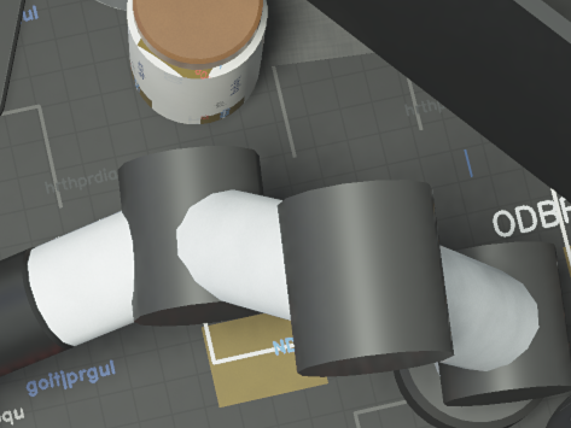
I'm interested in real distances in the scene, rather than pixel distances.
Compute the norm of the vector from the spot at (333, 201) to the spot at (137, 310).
14 cm

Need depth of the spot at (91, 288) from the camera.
105.9 cm

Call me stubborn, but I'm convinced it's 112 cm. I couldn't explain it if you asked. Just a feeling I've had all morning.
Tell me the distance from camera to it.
105.9 cm

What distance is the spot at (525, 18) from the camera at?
108.3 cm

